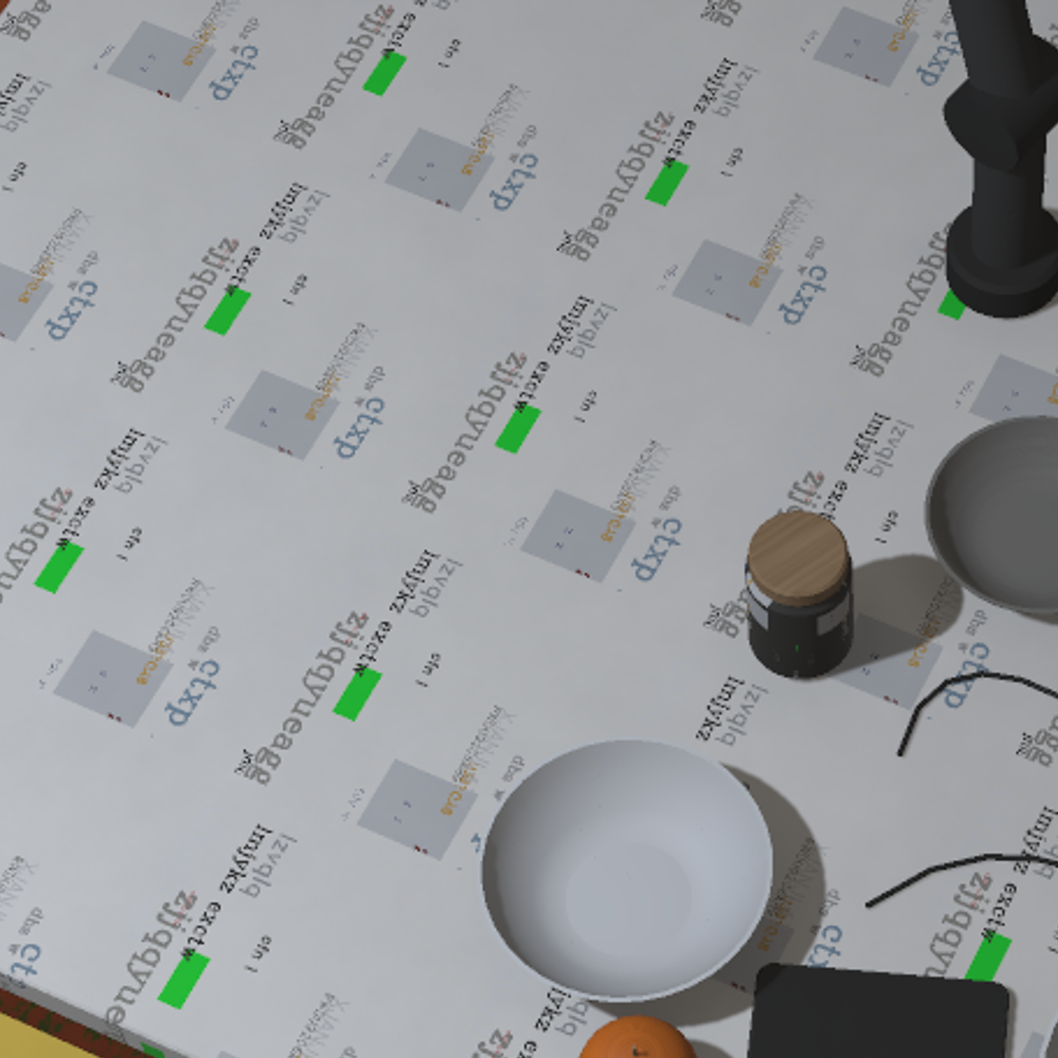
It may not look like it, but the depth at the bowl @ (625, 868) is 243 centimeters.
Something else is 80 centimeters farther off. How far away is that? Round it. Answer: 323 centimeters
